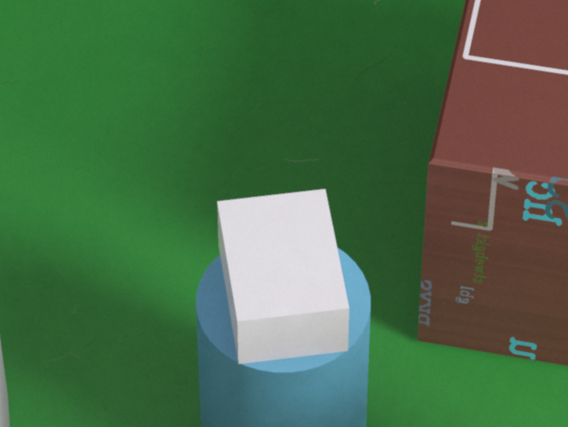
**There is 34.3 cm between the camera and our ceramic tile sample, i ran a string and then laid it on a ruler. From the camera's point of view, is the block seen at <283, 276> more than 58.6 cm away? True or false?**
False

